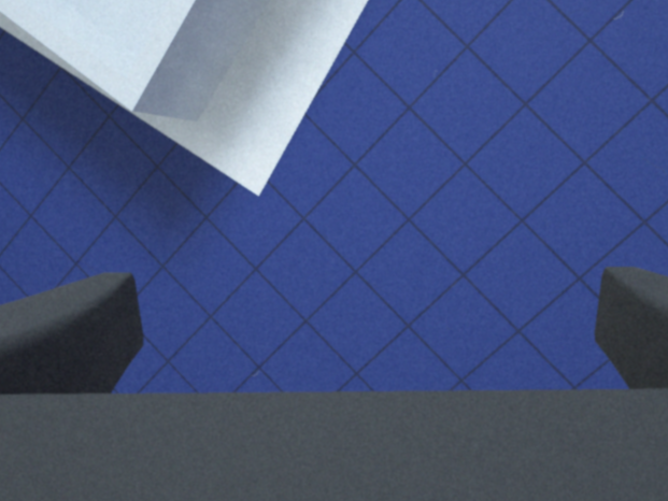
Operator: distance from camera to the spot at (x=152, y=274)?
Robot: 25.5 cm
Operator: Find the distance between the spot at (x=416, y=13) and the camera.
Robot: 21.3 cm
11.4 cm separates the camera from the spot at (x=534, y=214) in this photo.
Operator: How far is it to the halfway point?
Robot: 5.7 cm
